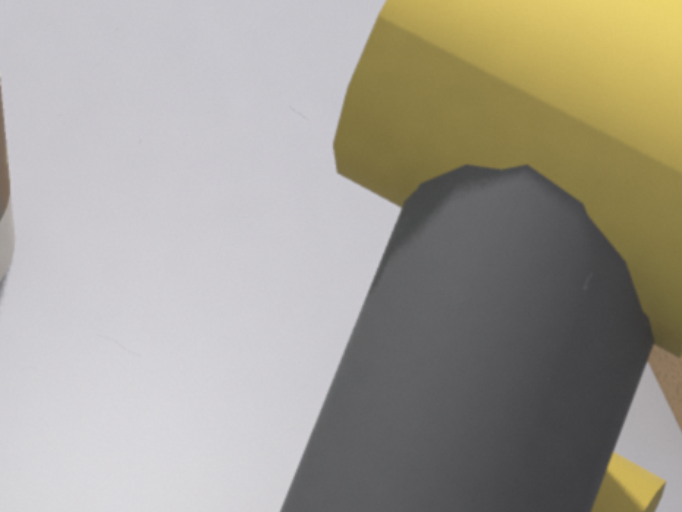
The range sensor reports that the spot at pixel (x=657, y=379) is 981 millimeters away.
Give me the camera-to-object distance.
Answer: 981 millimeters.
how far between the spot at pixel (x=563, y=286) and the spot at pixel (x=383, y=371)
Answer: 44 millimeters.
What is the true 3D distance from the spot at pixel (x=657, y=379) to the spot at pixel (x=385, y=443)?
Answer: 430 millimeters.
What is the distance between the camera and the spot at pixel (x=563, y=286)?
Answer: 568 millimeters.
